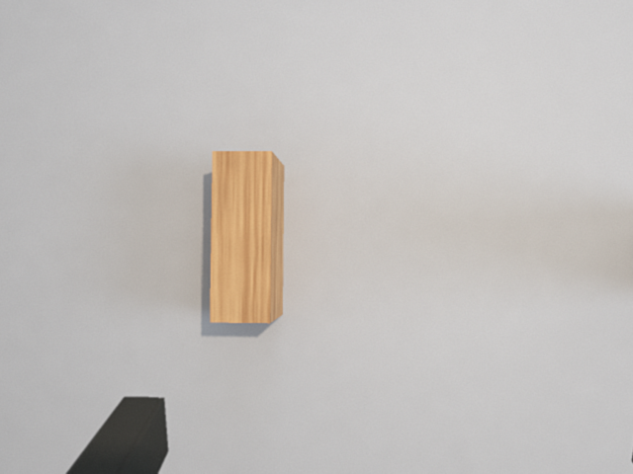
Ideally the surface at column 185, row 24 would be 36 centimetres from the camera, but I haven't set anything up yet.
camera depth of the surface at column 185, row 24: 38 centimetres.
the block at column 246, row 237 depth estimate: 32 centimetres.
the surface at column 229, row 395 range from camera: 36 centimetres.
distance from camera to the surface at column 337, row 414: 36 centimetres.
